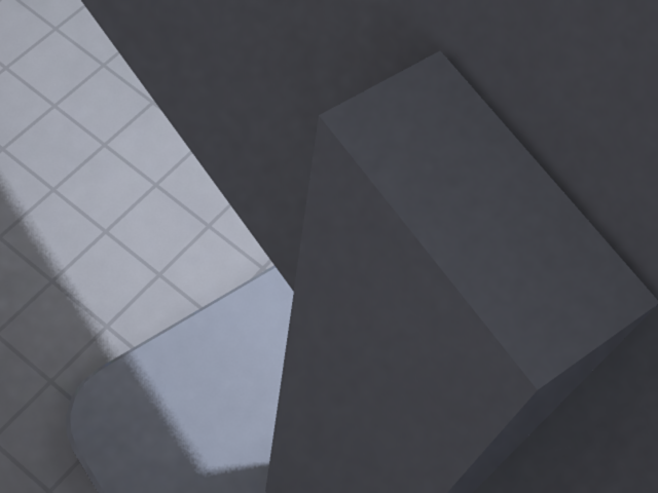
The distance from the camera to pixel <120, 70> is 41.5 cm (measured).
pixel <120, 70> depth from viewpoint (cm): 41.5
